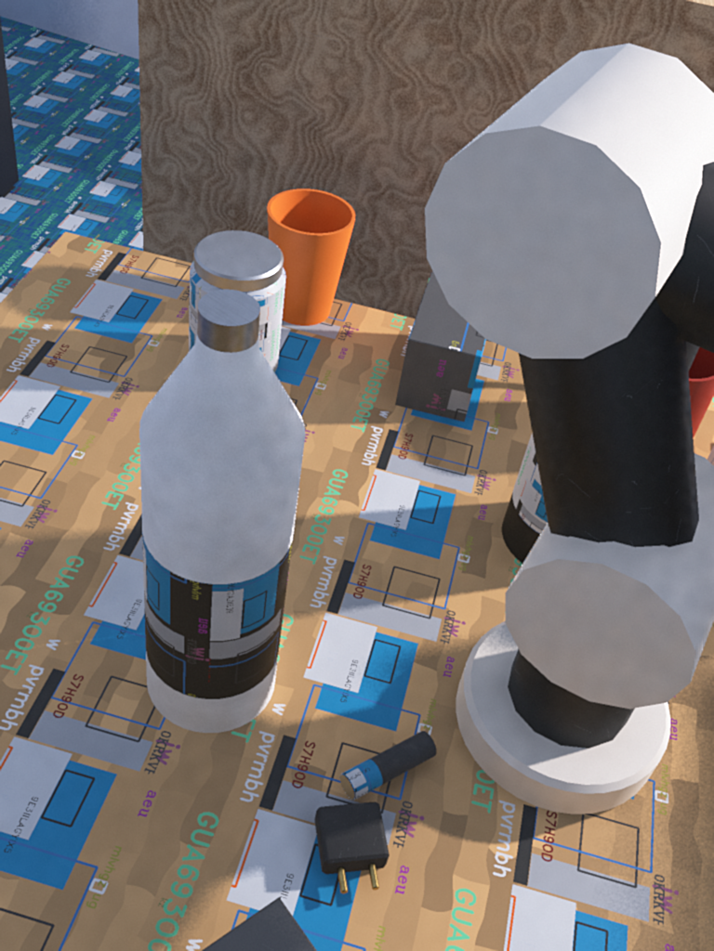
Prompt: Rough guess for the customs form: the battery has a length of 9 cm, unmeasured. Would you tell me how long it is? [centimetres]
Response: It's about 6.7cm long.

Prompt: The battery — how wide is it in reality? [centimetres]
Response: It measures about 1.7cm.

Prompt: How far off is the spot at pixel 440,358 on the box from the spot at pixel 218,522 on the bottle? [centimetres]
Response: It comes to 41cm.

